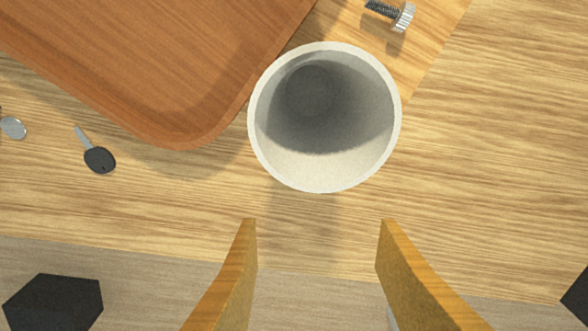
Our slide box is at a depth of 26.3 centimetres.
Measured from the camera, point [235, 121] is 22.8 centimetres away.
